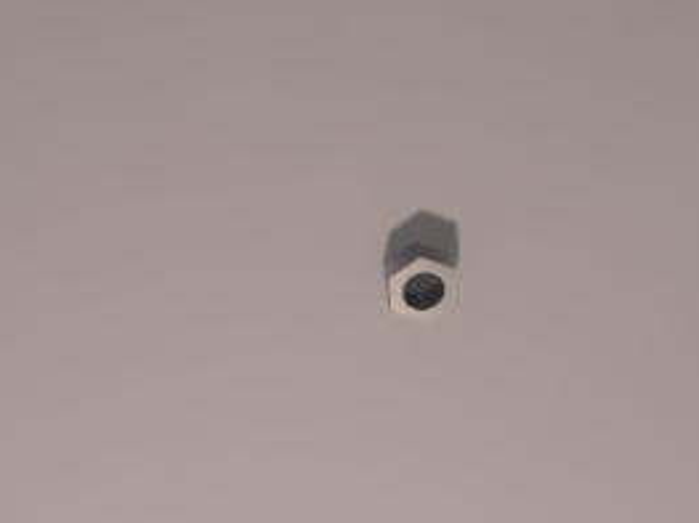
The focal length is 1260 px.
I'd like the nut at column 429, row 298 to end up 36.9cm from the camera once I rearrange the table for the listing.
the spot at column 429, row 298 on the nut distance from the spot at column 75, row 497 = 10.5cm.
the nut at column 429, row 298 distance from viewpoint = 30.4cm.
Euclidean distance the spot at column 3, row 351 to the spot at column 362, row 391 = 8.9cm.
